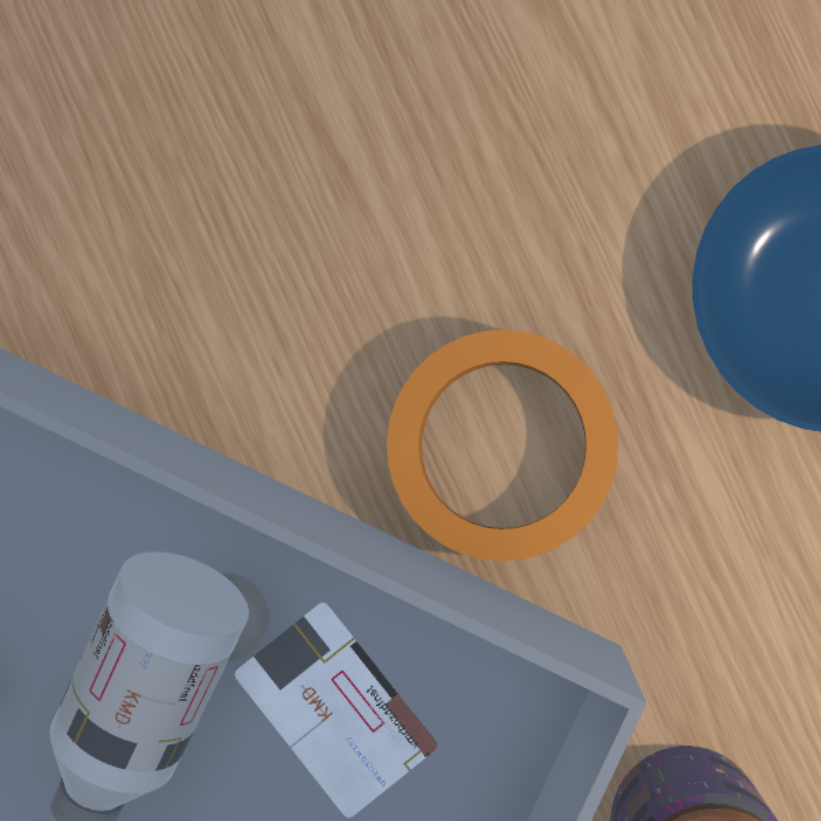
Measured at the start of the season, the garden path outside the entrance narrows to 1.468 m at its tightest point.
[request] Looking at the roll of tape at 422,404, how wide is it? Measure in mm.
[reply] 104 mm or so.
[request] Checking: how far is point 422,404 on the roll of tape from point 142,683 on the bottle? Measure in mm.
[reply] Somewhere around 175 mm.
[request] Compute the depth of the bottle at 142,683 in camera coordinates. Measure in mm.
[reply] Its depth is about 744 mm.
